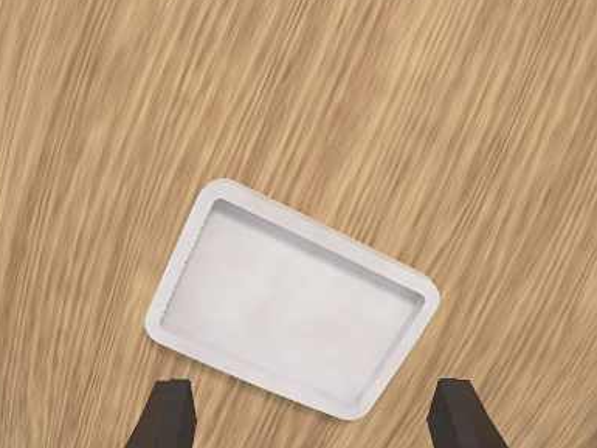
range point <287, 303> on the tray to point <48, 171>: 14 centimetres
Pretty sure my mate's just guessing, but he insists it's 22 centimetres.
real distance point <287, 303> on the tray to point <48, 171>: 14 centimetres
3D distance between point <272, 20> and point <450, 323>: 18 centimetres
